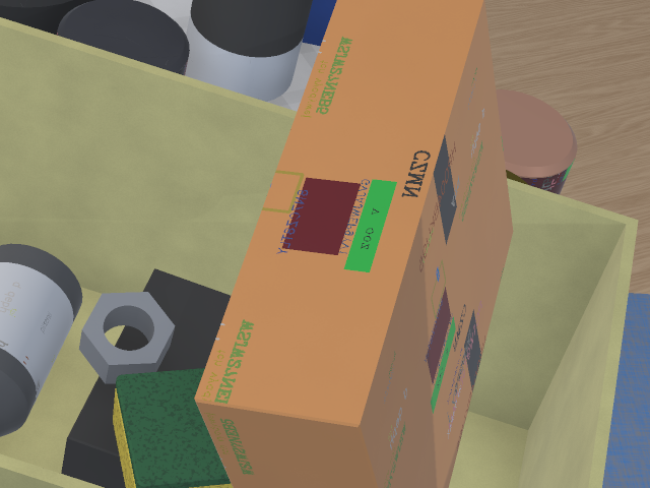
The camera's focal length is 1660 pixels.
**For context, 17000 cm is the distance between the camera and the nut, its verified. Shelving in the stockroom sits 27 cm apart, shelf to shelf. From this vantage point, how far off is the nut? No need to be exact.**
Roughly 81 cm. The 17000 cm figure must have the wrong number or unit.

